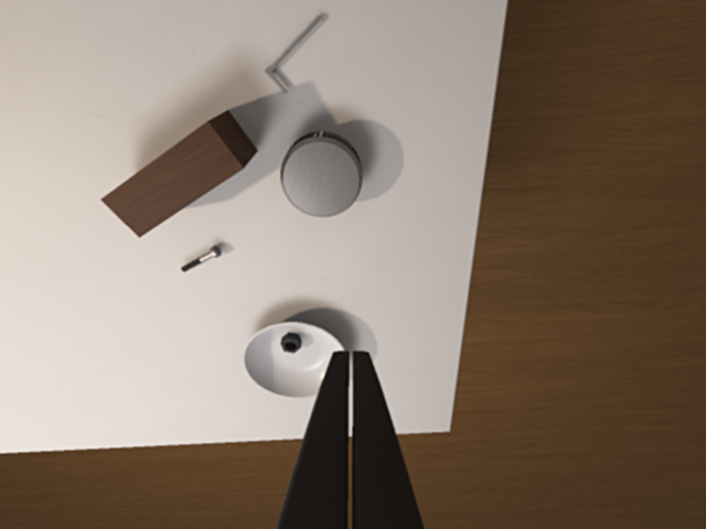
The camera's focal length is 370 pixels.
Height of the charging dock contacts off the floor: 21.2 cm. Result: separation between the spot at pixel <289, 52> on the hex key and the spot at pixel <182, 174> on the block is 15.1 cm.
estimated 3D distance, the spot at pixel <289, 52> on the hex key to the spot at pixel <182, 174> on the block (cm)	15.1
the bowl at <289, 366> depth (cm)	55.5
